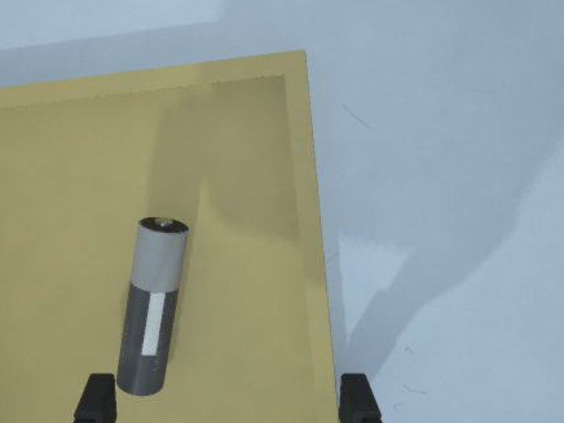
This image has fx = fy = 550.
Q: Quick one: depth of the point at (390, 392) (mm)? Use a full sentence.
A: The point at (390, 392) is at a depth of 172 millimeters.
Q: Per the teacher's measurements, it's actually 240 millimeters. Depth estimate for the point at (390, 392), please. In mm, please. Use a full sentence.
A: Relative to the camera, the point at (390, 392) sits at a depth of 240 millimeters.
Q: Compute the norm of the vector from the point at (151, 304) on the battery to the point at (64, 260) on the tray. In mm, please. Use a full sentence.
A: The distance from the point at (151, 304) on the battery to the point at (64, 260) on the tray is 49 millimeters.
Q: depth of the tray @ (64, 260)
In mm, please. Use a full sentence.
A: The tray @ (64, 260) has a depth from the camera of 231 millimeters.
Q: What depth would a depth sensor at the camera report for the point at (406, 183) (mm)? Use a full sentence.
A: The point at (406, 183) is at a depth of 218 millimeters.
